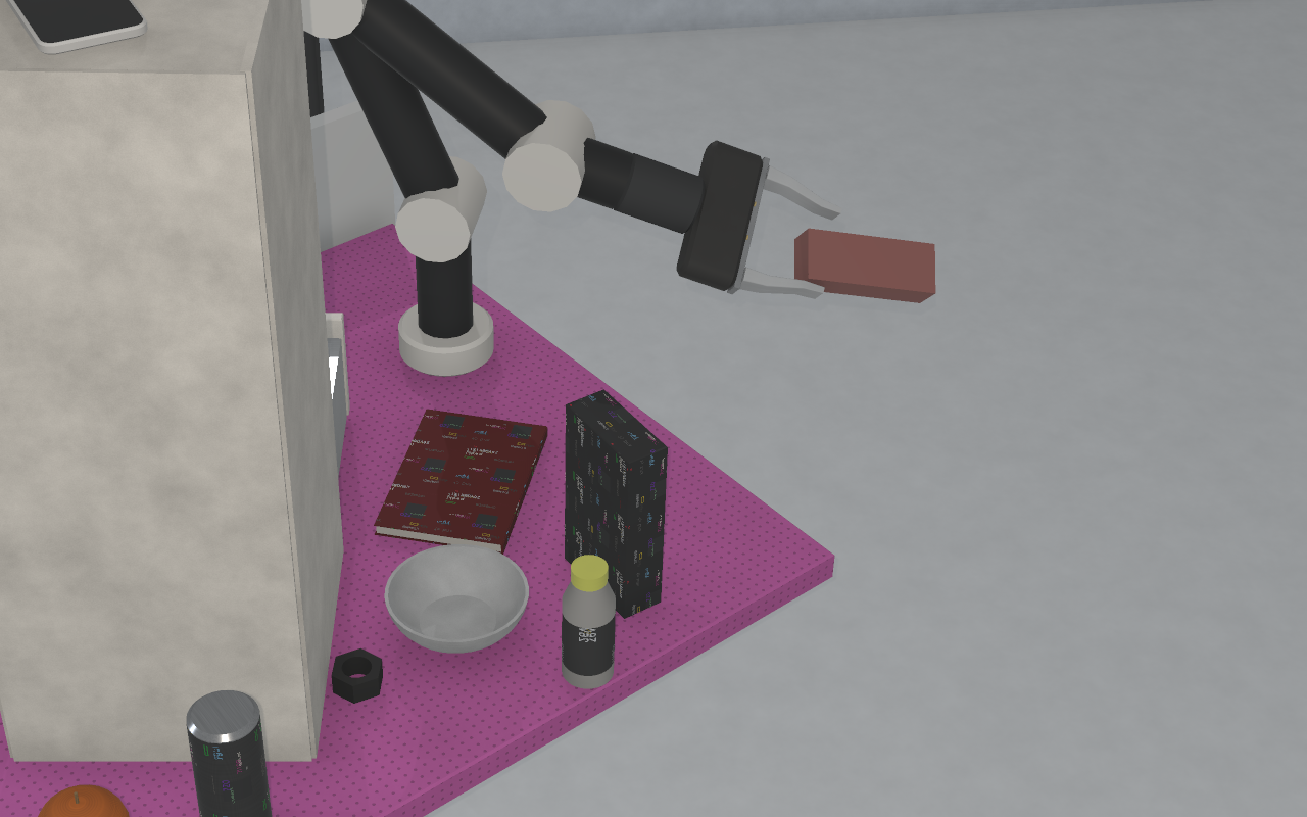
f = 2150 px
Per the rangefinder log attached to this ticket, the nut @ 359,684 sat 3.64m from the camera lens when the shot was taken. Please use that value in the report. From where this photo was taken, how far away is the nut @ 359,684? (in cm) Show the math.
Depth = 364.0 cm (given)
Answer: 364.0 cm
